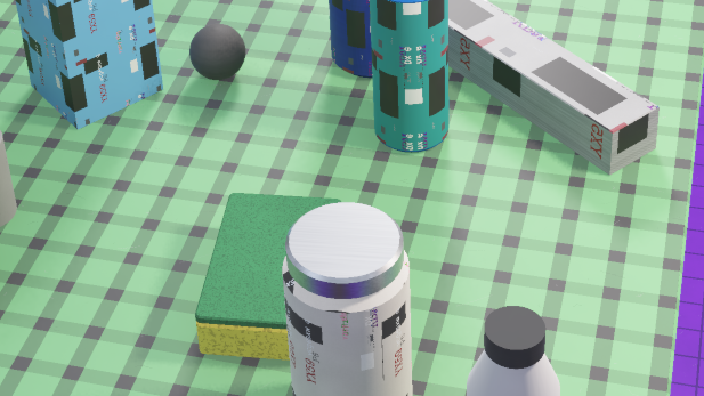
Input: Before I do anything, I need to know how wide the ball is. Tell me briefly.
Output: Somewhere near 4.2 cm.
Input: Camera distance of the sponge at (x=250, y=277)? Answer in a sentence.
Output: The depth is 95.2 cm.
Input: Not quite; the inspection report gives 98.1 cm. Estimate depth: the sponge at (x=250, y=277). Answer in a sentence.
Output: It's 98.1 cm, as stated.
